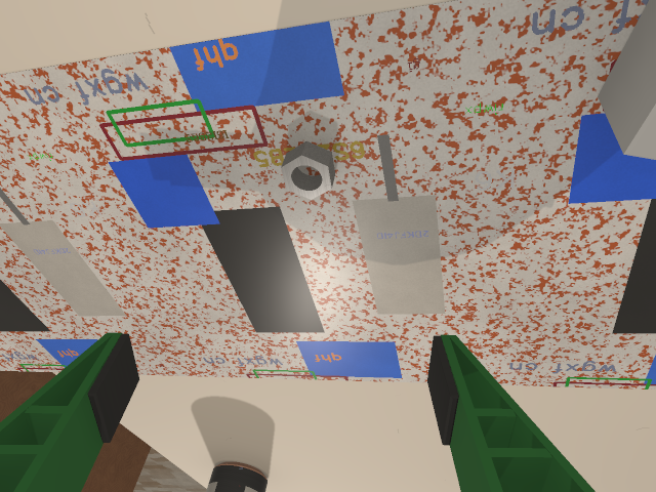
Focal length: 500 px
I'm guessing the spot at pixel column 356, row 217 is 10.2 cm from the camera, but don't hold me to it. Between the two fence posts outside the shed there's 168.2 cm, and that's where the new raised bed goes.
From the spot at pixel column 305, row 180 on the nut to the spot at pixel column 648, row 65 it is 12.3 cm.
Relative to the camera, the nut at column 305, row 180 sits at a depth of 20.9 cm.
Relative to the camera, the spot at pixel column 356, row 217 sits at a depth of 22.5 cm.
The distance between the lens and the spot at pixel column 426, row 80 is 17.4 cm.
